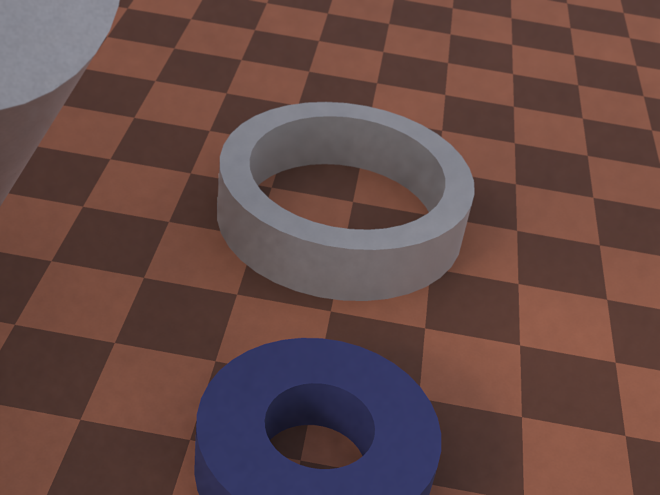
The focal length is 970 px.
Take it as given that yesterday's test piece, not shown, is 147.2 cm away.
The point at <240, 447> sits 27 cm from the camera.
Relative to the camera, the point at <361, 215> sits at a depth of 39.3 cm.
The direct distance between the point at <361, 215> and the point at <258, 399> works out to 12.7 cm.
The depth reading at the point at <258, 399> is 28.5 cm.
